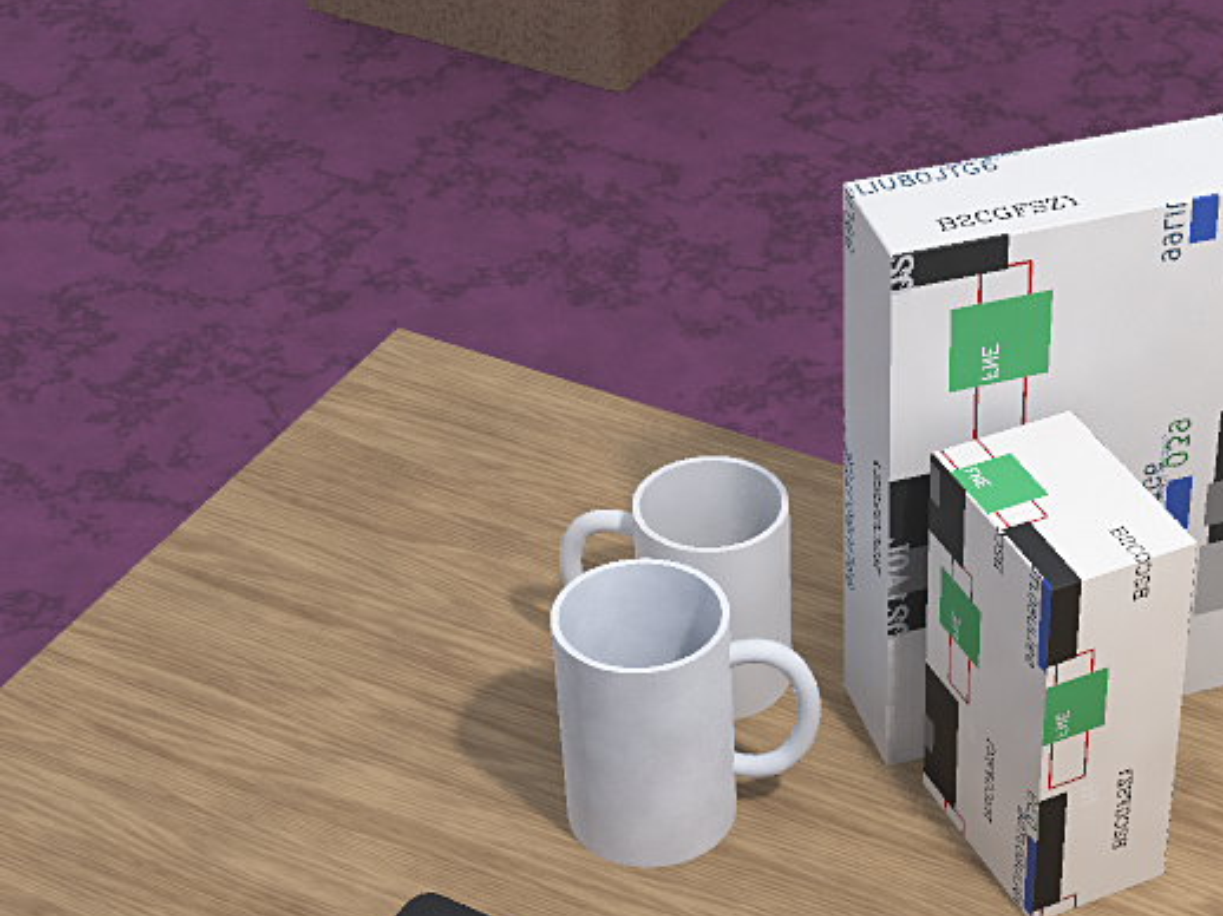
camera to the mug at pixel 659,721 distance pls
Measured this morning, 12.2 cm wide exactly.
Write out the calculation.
True span = 12.2 cm (your figure)
Endpoints: (561, 720), (818, 697)
Span in pixels = √((818 - 561)² + (720 - 697)²) = 258 px
Focal length ≈ 2930 px
Depth = focal length · true span / span in pixels = 2930 · 12.2 / 258 = 138.6 cm
